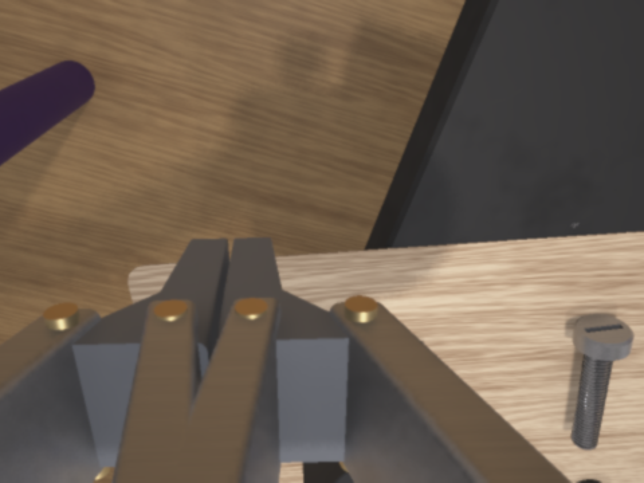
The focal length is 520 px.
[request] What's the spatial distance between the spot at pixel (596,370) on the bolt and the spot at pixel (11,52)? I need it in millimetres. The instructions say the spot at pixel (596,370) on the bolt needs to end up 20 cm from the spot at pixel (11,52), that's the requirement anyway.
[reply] 1144
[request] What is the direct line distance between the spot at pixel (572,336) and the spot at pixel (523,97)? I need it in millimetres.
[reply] 114
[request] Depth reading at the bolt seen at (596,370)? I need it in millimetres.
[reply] 243
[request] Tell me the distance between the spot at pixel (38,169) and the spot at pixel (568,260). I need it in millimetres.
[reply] 1161
